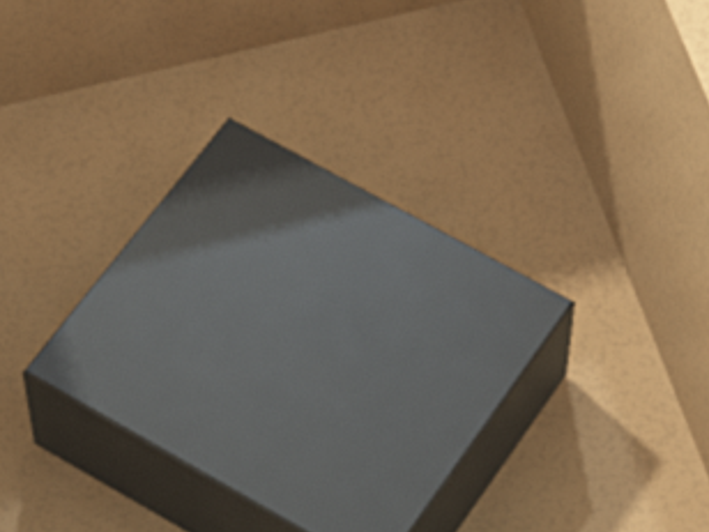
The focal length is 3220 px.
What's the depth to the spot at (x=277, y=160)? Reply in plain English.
It's 809 mm away.
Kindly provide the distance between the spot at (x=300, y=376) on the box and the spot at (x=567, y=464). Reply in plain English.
About 76 mm apart.
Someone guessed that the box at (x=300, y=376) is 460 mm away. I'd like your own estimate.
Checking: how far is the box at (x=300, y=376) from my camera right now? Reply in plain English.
Its depth is about 775 mm.
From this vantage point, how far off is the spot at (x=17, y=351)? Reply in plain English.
Roughly 821 mm.
